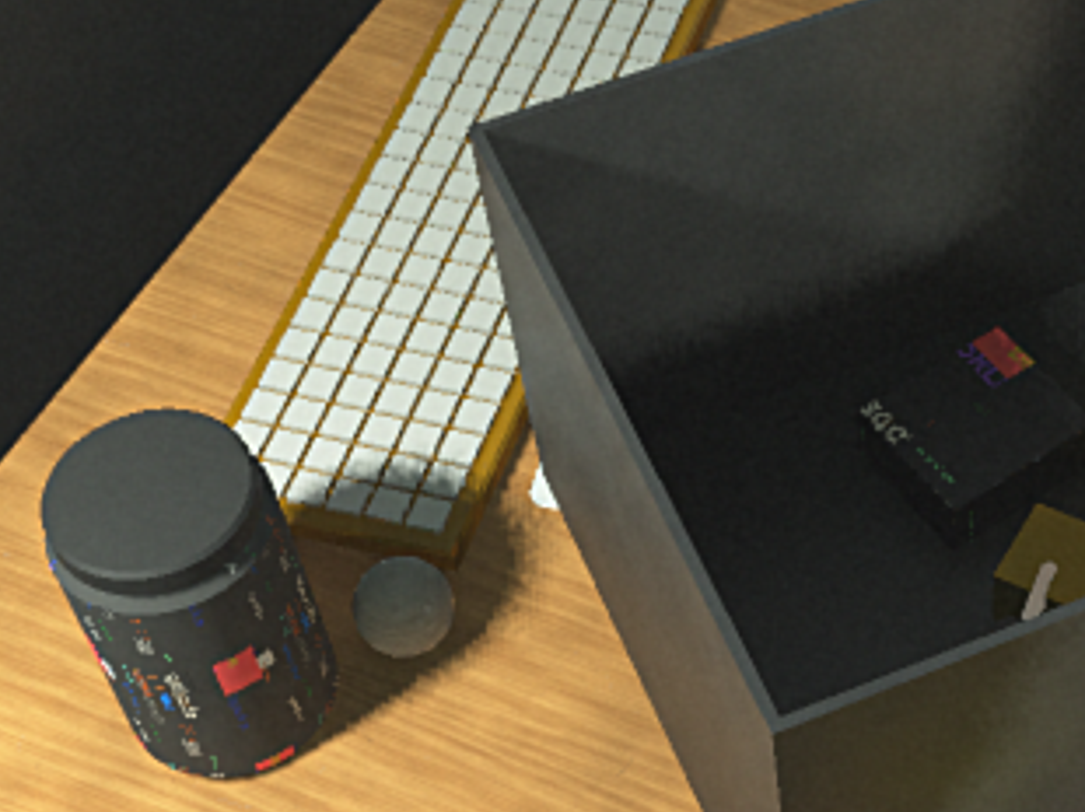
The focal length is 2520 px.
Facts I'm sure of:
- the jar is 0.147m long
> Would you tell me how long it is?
0.147m.
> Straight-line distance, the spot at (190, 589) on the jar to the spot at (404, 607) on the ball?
0.112m.
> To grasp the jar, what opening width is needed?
0.079m.
